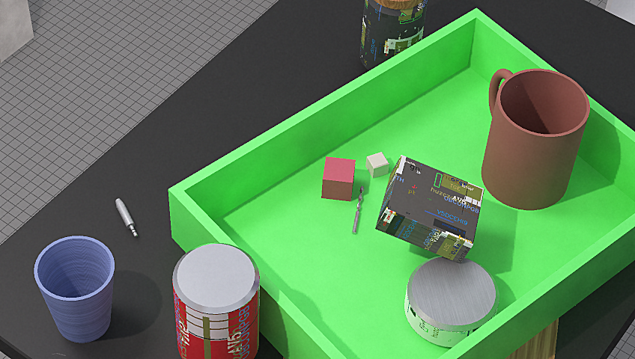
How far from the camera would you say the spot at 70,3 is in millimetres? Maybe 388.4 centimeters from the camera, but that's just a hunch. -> 2783 mm
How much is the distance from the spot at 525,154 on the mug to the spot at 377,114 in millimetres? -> 187 mm
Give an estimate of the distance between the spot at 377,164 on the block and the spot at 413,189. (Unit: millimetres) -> 105 mm
